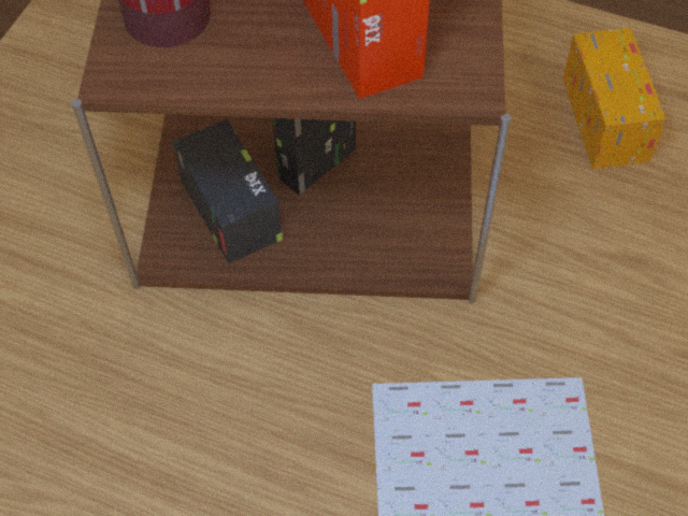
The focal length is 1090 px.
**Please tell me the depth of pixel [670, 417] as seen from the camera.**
106.3 centimetres.

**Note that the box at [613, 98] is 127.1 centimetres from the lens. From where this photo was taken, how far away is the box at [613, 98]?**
127.1 centimetres.

